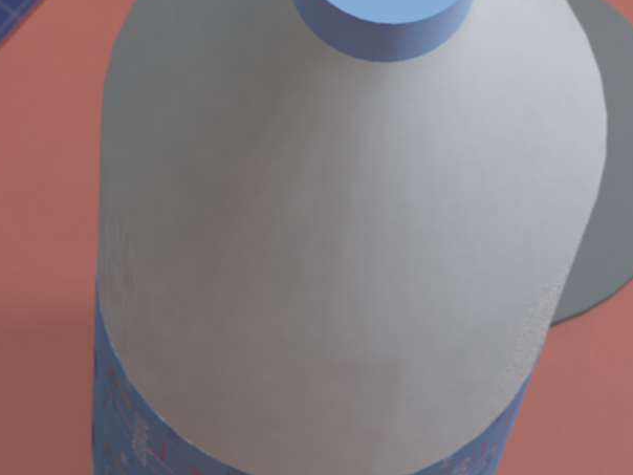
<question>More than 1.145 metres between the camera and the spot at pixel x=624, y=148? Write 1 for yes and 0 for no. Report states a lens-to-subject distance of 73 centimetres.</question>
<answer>0</answer>
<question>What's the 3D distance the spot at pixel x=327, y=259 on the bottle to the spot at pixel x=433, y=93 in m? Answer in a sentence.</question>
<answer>I get 0.03 metres.</answer>
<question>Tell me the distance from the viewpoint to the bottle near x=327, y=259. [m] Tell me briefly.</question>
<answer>0.513 metres.</answer>
